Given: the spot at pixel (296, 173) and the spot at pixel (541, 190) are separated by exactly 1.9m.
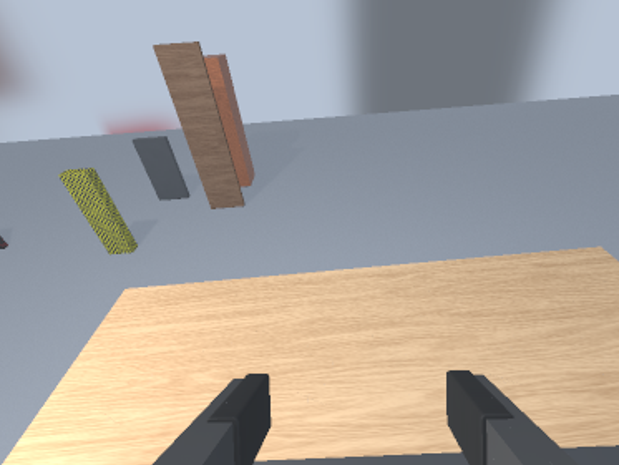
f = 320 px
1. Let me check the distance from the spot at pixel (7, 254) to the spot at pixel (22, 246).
I get 0.09m.
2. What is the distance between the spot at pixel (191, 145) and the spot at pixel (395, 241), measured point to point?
I get 1.43m.
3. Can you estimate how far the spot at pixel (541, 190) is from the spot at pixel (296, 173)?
It's 1.9m.
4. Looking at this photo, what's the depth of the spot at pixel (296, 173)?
2.85m.
